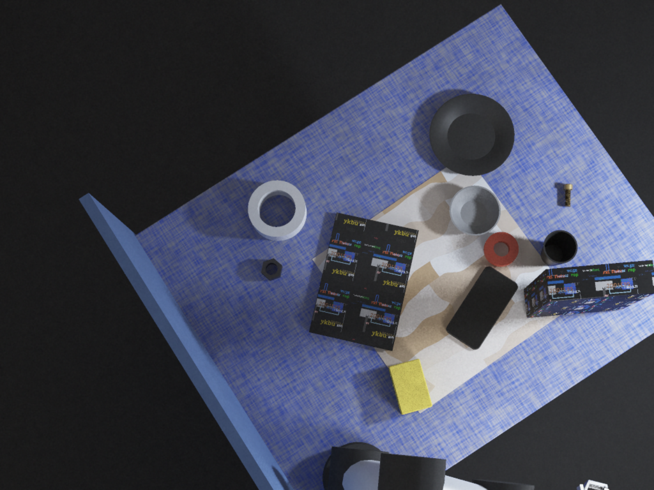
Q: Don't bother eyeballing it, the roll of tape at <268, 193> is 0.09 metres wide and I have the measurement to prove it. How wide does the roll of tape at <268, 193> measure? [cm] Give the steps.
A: Real size = 9.0 cm (given)
There's nothing to calculate: the width is 9.0 cm.
